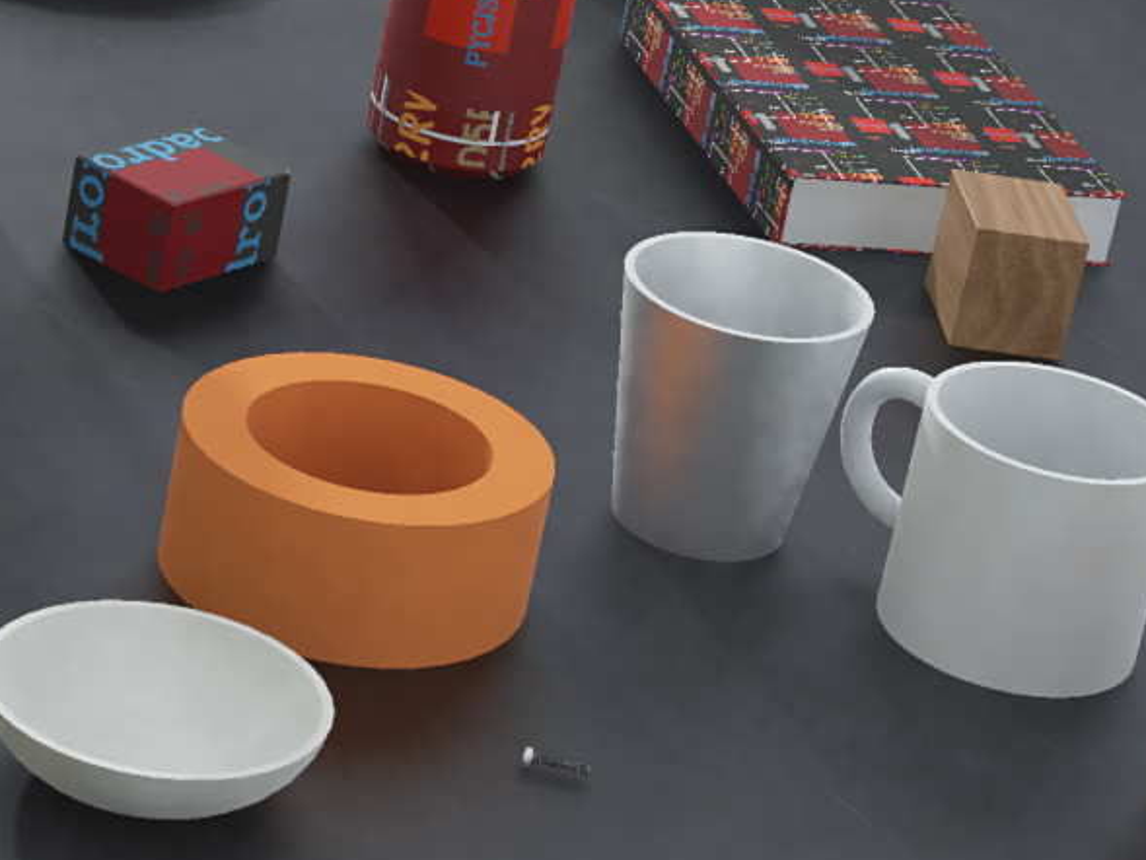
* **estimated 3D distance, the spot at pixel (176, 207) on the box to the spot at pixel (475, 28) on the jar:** 18 cm
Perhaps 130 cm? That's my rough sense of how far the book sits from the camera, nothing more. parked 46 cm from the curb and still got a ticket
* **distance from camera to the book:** 182 cm
